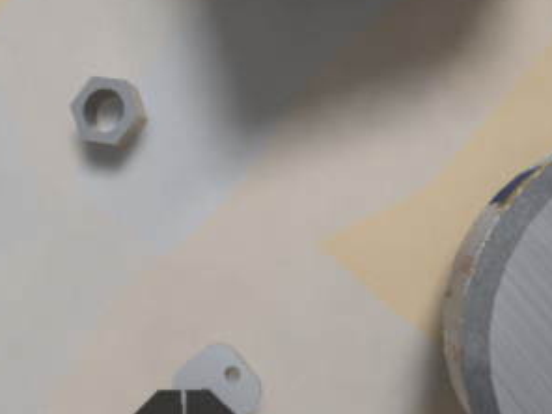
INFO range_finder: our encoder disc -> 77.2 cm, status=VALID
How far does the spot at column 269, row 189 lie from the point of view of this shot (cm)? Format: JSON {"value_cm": 16}
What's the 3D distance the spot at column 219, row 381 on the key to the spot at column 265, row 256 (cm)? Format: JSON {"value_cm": 3.2}
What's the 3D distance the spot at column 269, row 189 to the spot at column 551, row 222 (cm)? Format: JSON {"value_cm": 6.3}
